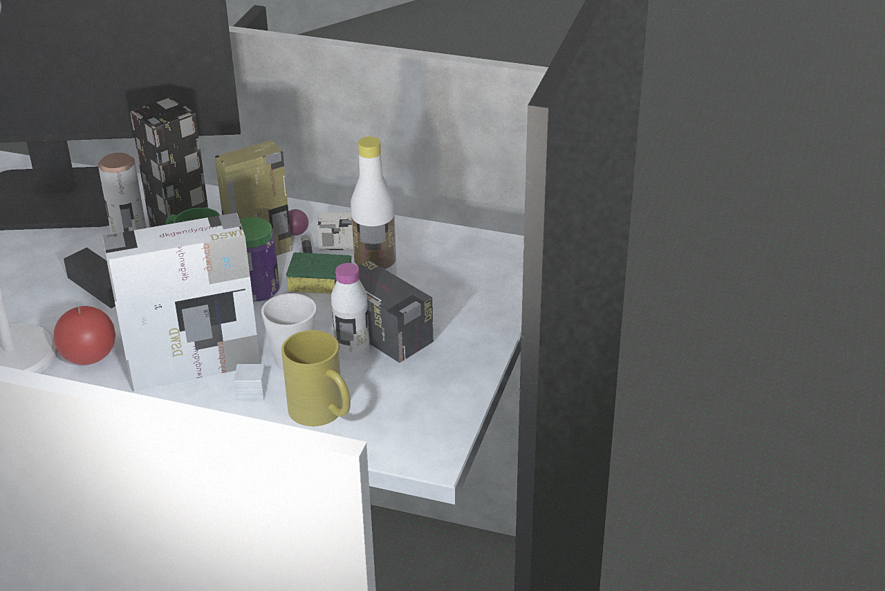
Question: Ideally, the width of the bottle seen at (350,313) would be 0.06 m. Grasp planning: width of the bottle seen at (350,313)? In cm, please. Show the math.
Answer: Depth ≈ 176.1 cm
Edge pixels: (332, 312), (367, 310)
Span in the image = √((367 - 332)² + (312 - 310)²) = 35 px
Focal length ≈ 1340 px
True span = depth × span in the image / focal length = 176.1 × 35 / 1340 = 4.6 cm
